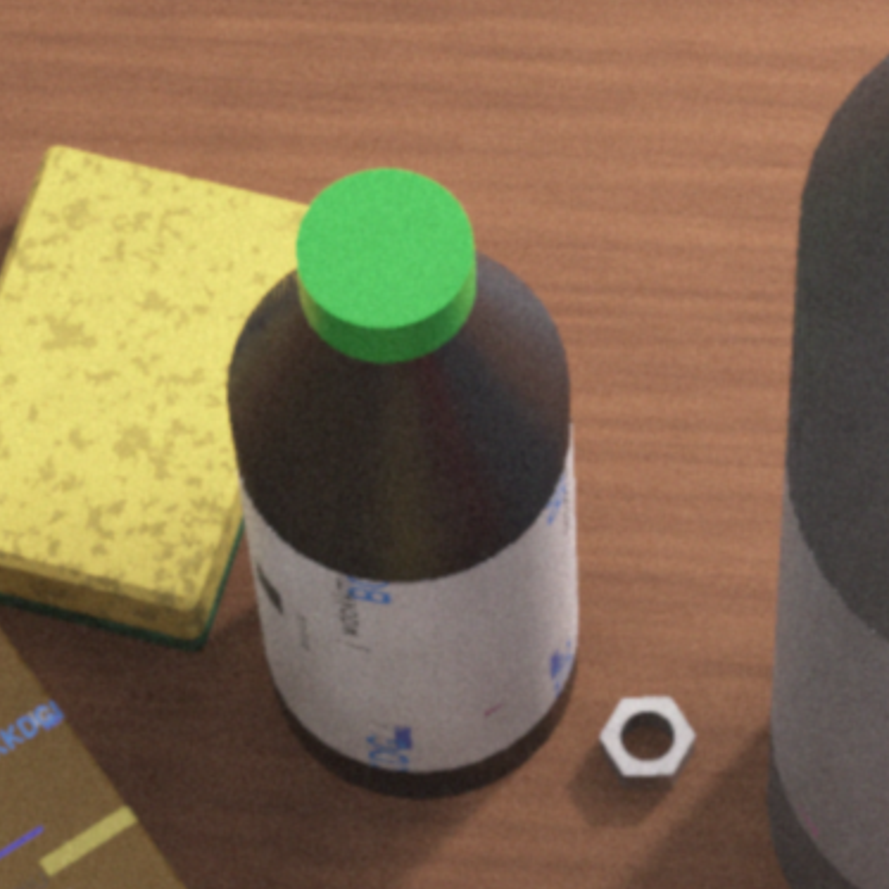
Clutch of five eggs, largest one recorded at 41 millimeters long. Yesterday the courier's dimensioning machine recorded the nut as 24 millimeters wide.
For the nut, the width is 24 millimeters.
